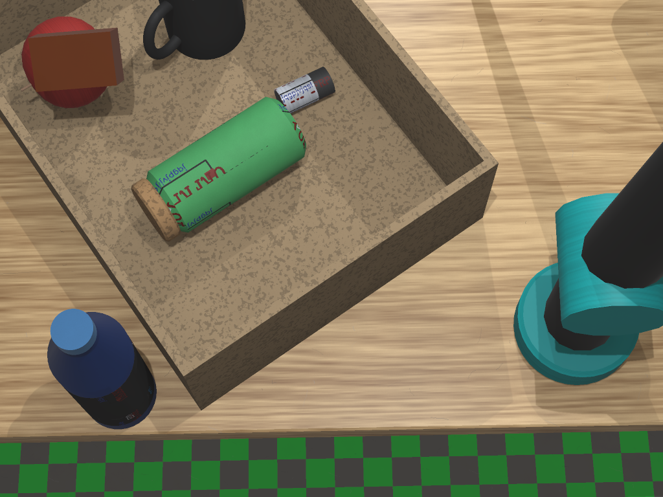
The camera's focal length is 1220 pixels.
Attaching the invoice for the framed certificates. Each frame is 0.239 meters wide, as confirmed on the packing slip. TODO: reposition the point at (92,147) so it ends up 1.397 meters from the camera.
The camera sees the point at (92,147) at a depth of 1.112 meters.
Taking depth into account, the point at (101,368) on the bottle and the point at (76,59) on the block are 0.283 meters apart.
